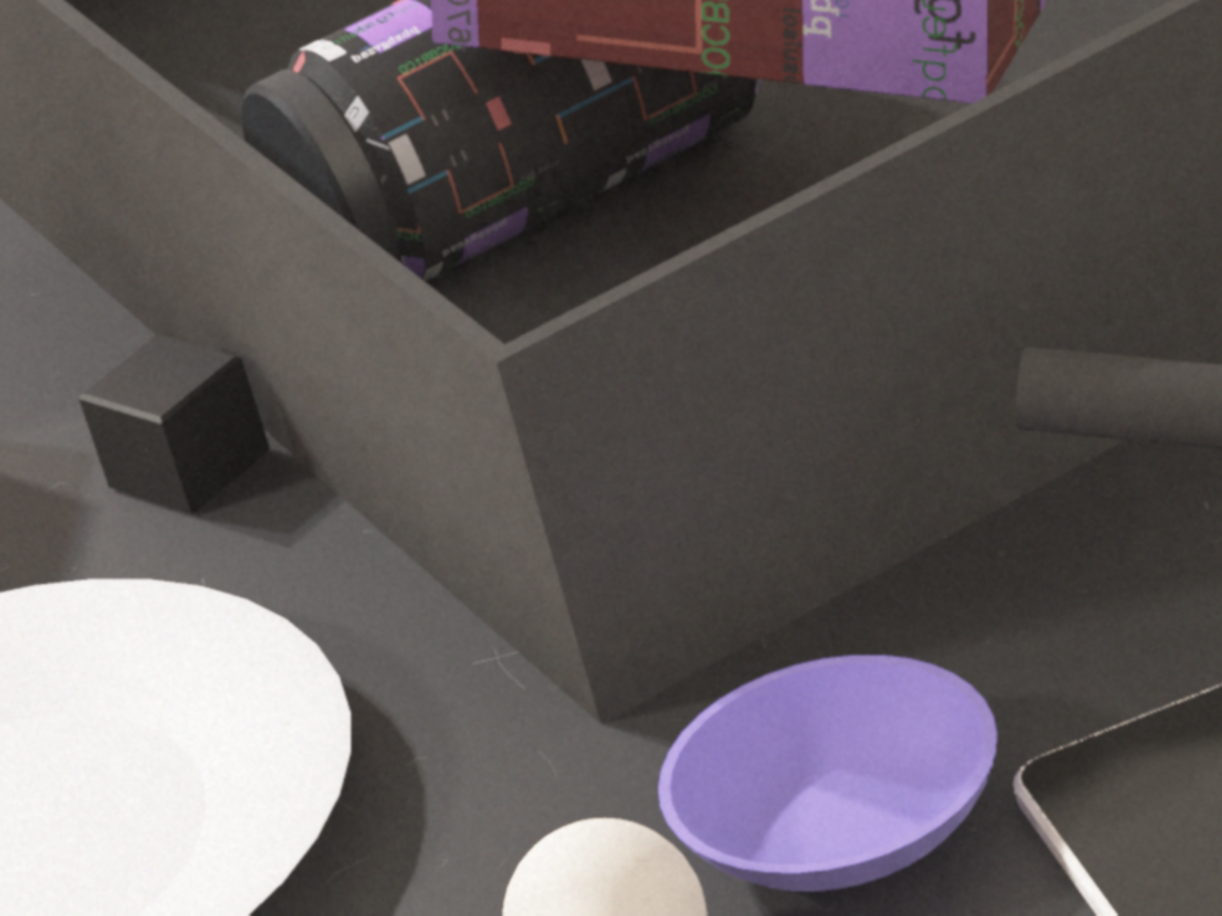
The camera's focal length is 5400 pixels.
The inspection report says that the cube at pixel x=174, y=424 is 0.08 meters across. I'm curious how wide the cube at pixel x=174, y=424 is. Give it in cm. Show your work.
Physical size ≈ 8.0 cm (given)
No estimate is needed, so the answer is 8.0 cm.
